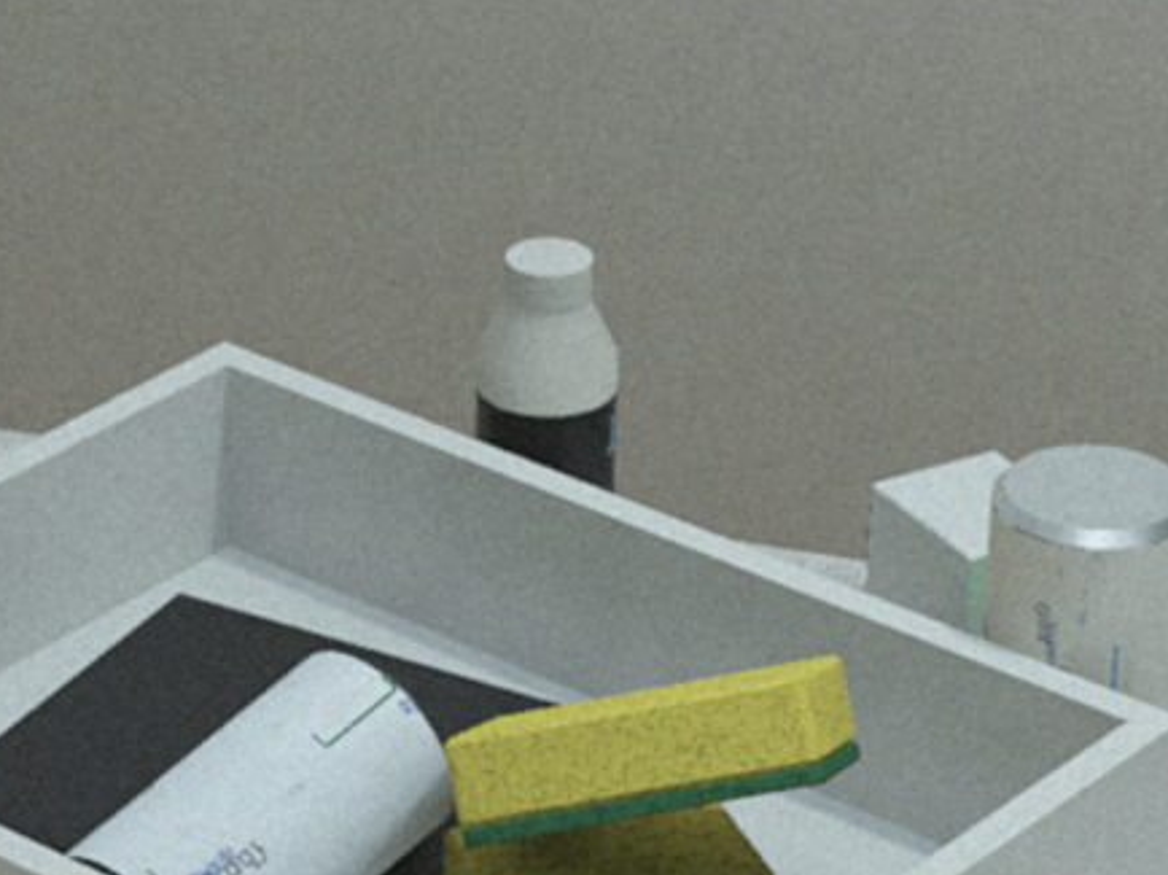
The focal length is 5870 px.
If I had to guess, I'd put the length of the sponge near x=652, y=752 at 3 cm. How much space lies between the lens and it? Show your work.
Physical size ≈ 12.5 cm
Endpoints: (452, 789), (851, 715)
Size in pixels = √((851 − 452)² + (789 − 715)²) = 406 px
Distance = focal length × physical size / size in pixels = 5870 × 12.5 / 406 = 180.7 cm
